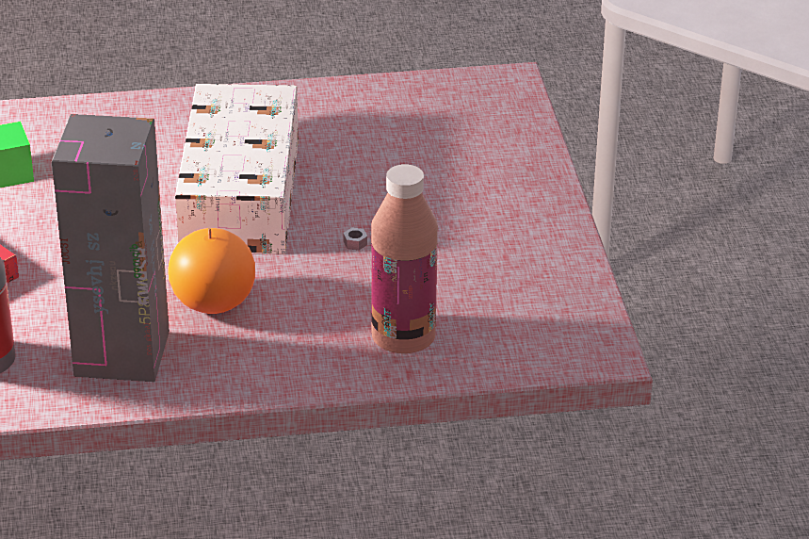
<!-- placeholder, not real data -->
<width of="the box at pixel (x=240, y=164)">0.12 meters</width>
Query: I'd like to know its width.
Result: 0.1 meters
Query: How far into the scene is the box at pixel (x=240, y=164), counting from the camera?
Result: 2 meters
